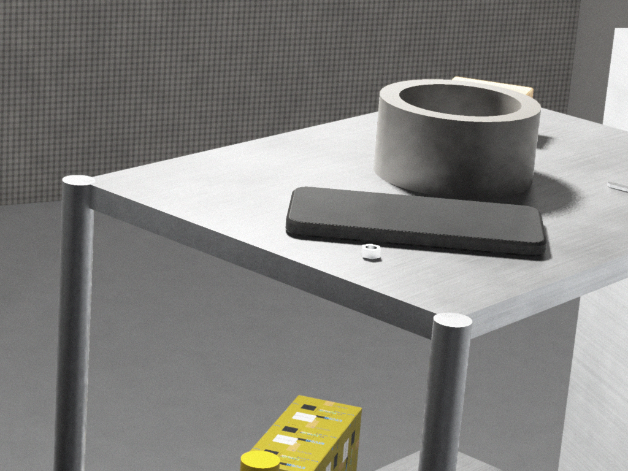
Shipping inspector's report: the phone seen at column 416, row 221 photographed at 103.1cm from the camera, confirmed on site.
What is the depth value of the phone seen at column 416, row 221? 103.1cm.
